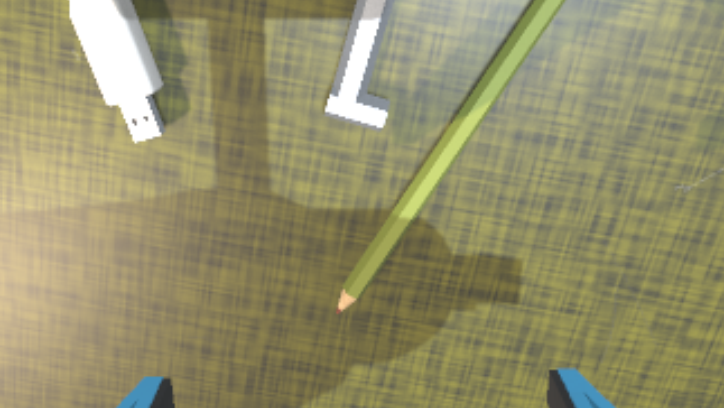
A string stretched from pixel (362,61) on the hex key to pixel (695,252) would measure 117 mm.
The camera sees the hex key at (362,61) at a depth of 182 mm.
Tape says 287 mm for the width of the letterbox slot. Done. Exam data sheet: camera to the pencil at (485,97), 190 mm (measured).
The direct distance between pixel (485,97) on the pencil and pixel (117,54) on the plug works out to 102 mm.
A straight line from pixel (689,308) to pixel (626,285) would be 22 mm long.
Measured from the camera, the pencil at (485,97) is 190 mm away.
